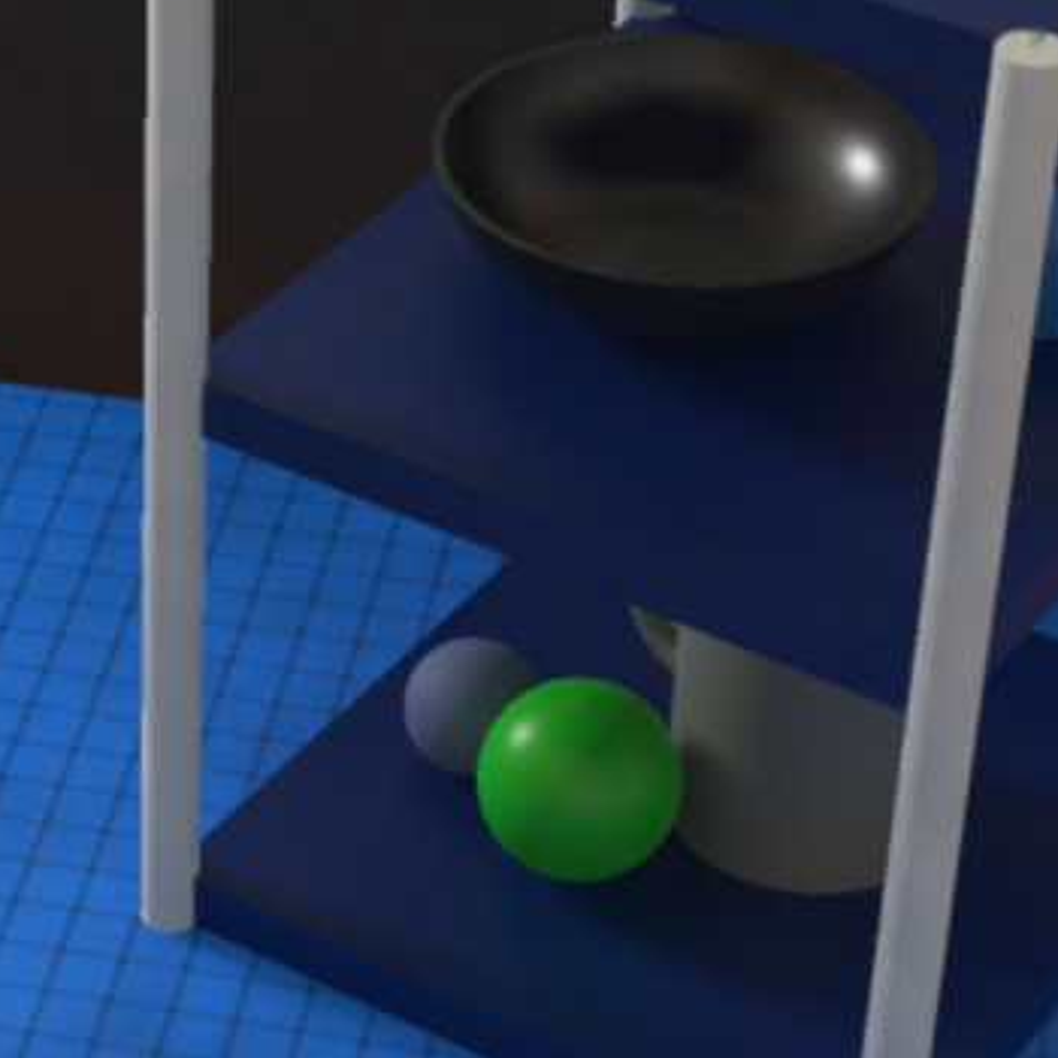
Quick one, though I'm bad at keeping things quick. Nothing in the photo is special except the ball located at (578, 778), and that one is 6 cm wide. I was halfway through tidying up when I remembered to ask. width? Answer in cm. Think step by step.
True span ≈ 6.0 cm (your figure)
So the width is 6.0 cm.
